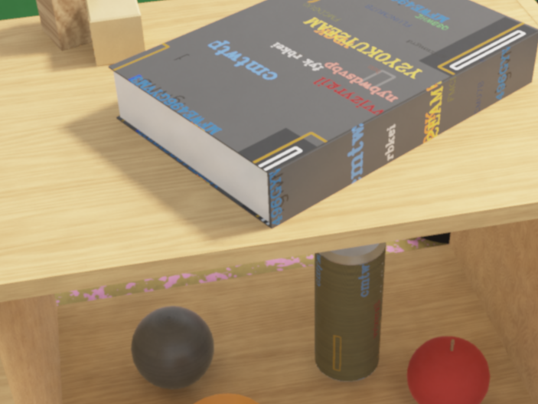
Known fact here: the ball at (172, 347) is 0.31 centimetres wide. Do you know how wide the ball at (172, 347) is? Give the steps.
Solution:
0.31 centimetres can't be right, so I'll go by the picture.
Distance ~ 77.0 cm
Edge pixels: (143, 376), (201, 318)
Size in pixels = sqrt((201 - 143)**2 + (376 - 318)**2) = 82 px
Focal length ~ 980 px
True size = distance * size in pixels / focal length = 77.0 * 82 / 980 = 6.4 cm
